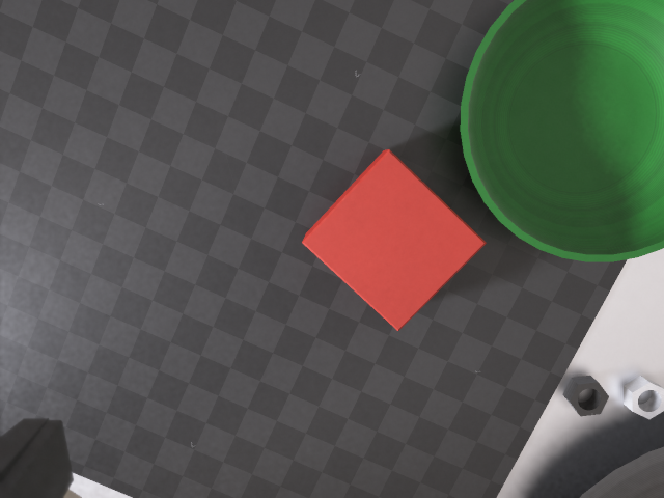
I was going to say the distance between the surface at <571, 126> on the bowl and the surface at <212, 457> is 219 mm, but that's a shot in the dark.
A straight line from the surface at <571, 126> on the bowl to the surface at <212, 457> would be 229 mm long.
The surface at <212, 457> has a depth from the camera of 277 mm.
